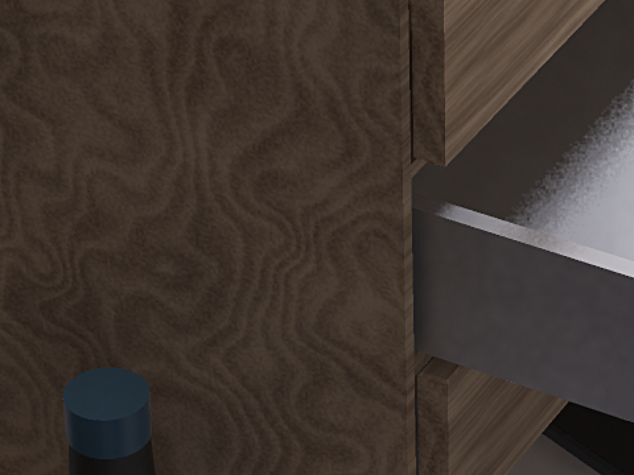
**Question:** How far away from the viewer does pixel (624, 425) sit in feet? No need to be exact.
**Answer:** 5

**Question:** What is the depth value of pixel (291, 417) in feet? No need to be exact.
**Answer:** 5

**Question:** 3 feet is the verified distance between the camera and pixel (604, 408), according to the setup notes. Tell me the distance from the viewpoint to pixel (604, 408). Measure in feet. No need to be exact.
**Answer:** 3

